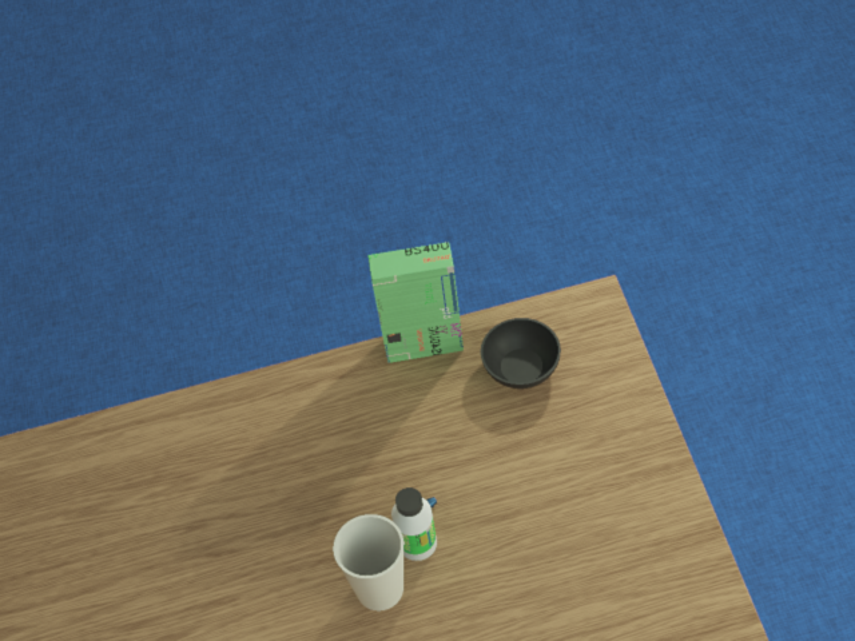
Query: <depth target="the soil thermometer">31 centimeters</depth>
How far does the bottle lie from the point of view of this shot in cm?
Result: 170 centimeters.
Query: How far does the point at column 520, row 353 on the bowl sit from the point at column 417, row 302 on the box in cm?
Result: 16 centimeters.
